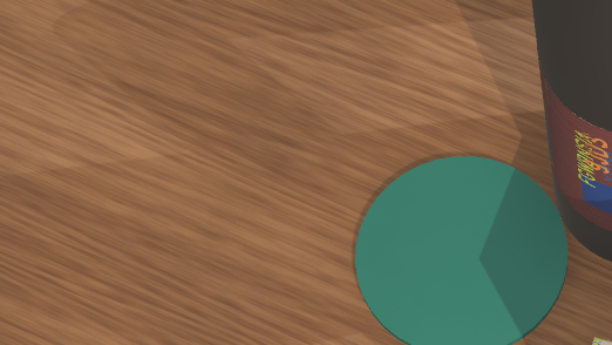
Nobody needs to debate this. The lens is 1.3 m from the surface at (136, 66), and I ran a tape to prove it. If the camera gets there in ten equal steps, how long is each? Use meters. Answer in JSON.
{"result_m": 0.13}
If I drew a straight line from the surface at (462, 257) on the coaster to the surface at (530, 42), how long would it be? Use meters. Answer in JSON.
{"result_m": 0.12}
